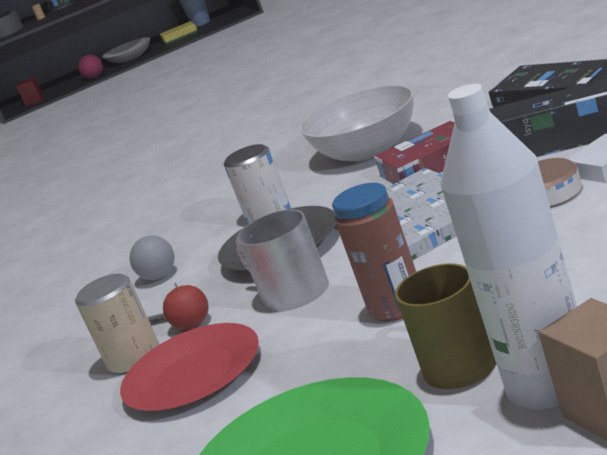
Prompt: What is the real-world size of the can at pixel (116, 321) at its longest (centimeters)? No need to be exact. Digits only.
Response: 12

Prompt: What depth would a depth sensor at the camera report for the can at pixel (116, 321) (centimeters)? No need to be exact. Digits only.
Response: 133

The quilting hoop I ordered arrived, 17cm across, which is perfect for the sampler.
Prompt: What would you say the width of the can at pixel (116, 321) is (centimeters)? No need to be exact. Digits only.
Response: 7

